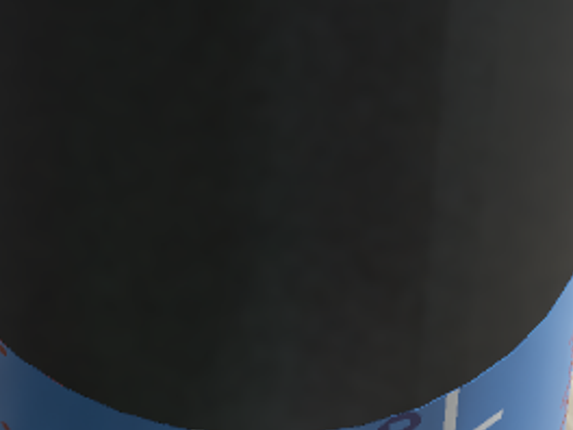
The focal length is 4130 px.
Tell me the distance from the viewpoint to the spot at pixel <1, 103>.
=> 48.6 centimetres
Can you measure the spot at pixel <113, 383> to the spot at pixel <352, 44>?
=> 7.1 centimetres
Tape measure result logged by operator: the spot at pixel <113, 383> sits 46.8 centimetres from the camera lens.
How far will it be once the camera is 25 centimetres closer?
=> 21.8 centimetres
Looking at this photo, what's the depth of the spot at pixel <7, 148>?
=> 44.9 centimetres
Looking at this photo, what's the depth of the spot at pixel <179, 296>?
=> 45.2 centimetres
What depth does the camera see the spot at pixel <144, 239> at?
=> 44.7 centimetres
